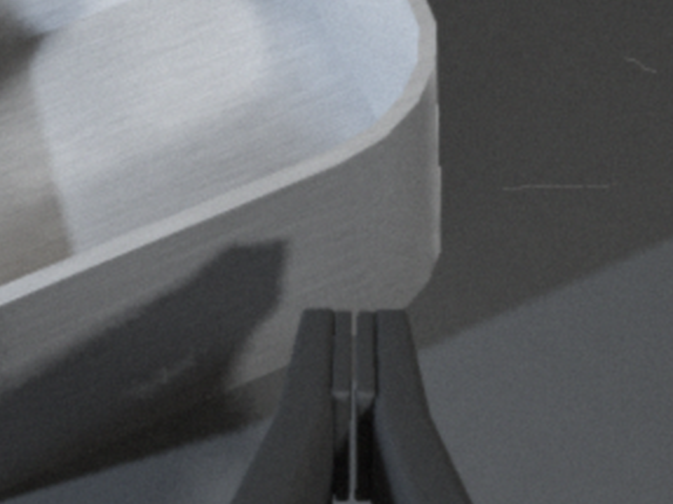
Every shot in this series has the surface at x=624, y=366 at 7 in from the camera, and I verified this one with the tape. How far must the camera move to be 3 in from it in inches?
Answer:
4 in
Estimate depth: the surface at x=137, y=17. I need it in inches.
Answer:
about 10 in
